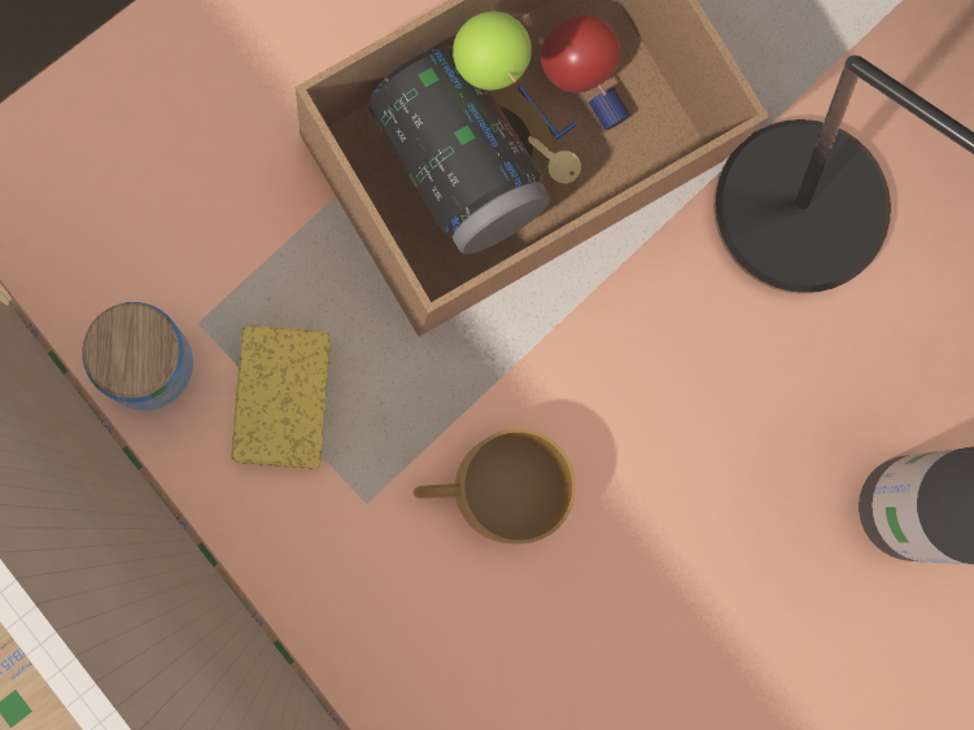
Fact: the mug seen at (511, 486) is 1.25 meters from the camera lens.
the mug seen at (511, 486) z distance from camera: 1.25 meters.
